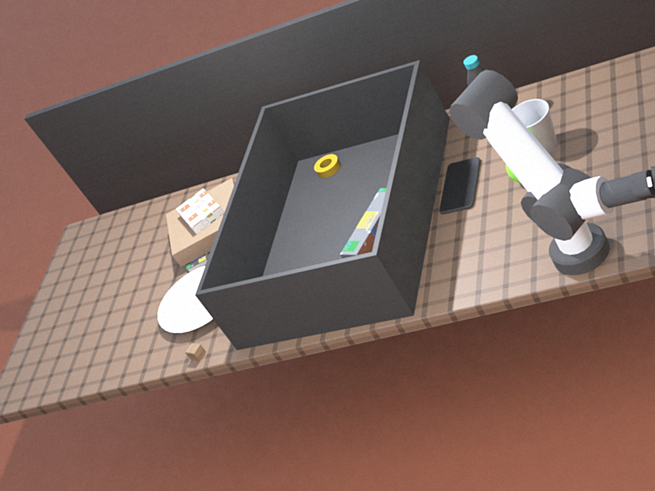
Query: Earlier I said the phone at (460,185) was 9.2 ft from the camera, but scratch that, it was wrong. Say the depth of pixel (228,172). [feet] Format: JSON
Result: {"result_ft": 10.4}
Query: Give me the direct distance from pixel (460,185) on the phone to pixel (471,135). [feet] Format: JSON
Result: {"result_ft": 1.5}
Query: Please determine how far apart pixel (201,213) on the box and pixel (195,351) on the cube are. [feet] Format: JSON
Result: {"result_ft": 1.3}
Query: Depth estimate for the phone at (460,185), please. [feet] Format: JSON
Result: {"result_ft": 8.2}
